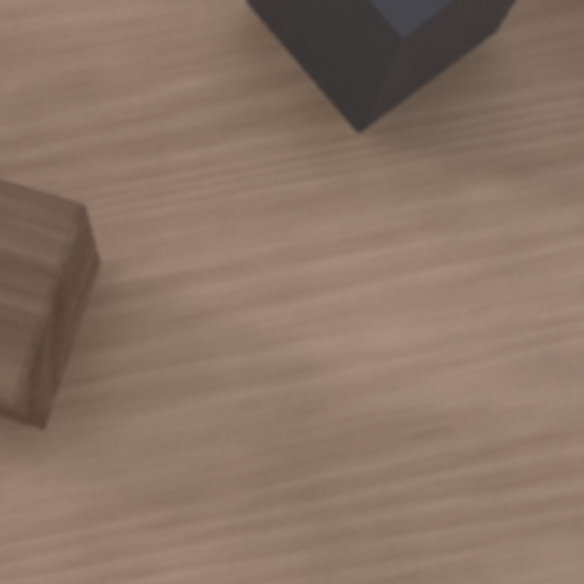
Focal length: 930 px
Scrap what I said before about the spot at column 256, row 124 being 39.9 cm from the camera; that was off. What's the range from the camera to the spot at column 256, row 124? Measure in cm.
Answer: 22
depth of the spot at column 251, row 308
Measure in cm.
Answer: 20.8
